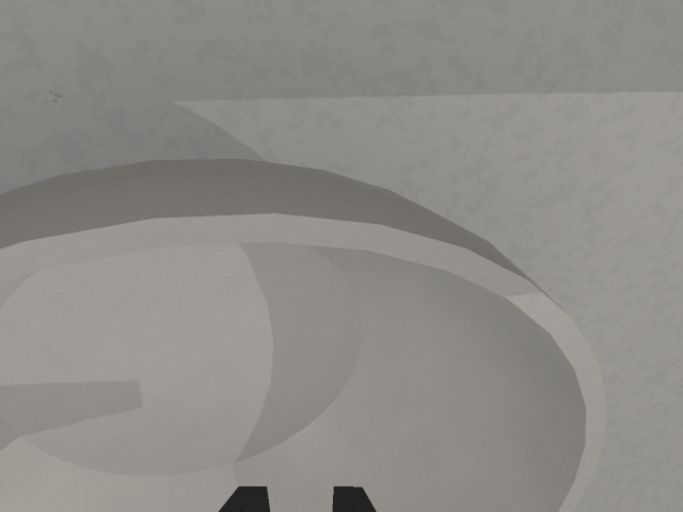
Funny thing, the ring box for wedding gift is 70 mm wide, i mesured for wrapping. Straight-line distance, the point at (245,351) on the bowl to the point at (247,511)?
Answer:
That's roughly 28 mm.
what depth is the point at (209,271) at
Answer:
109 mm or so.
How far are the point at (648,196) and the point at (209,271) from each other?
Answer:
They're about 80 mm apart.
